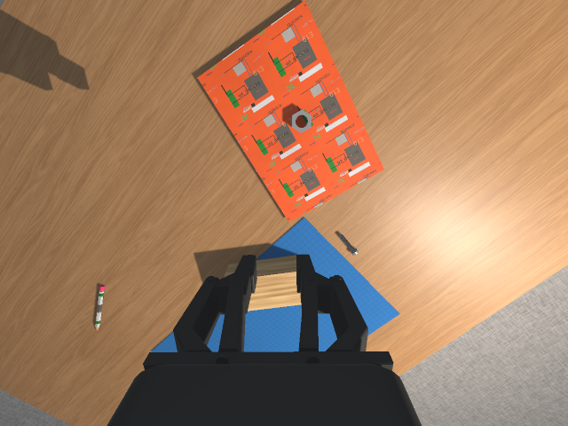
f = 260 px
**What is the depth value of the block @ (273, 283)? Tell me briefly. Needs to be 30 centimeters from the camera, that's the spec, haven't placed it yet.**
39 centimeters or so.

